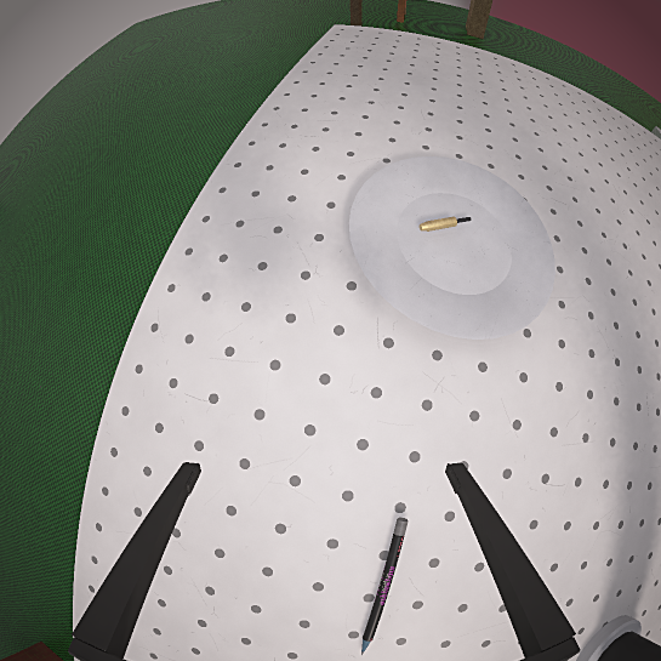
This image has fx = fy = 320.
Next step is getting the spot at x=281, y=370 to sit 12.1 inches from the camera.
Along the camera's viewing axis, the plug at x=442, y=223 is 10.3 inches out.
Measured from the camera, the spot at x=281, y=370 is 9.4 inches away.
